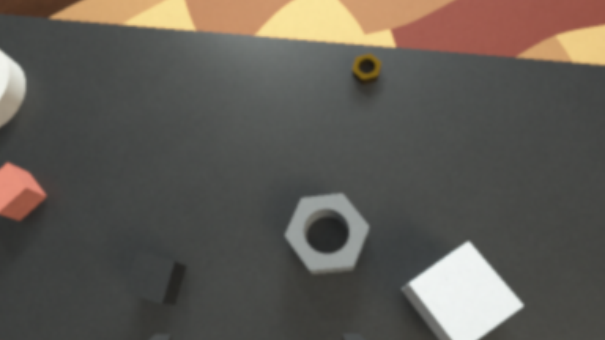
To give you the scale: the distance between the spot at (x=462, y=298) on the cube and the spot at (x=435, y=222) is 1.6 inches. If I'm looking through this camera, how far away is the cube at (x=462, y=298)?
~7 inches.
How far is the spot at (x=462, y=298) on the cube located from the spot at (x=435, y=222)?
1.6 inches.
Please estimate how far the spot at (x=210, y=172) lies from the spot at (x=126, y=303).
~2.7 inches.
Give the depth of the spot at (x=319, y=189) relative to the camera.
~8.7 inches.
